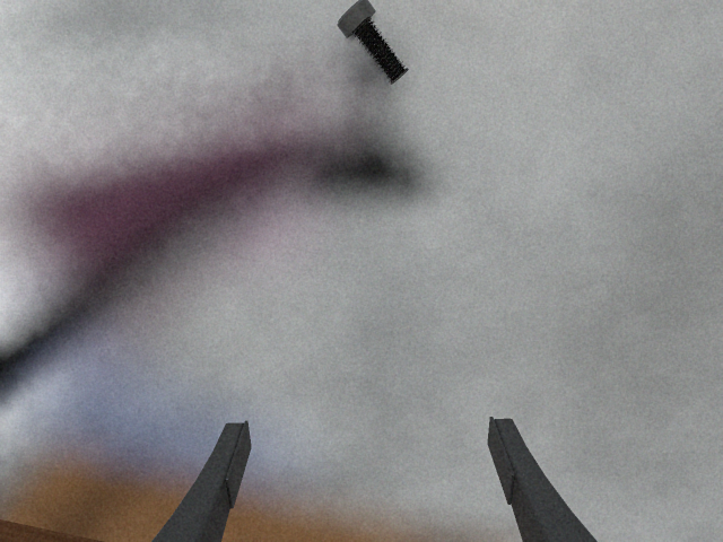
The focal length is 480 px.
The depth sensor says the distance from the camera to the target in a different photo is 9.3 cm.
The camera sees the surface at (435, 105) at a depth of 21.2 cm.
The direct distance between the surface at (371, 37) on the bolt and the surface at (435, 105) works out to 4.1 cm.
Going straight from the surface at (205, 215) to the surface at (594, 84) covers 18.7 cm.
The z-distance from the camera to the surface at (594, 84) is 20.7 cm.
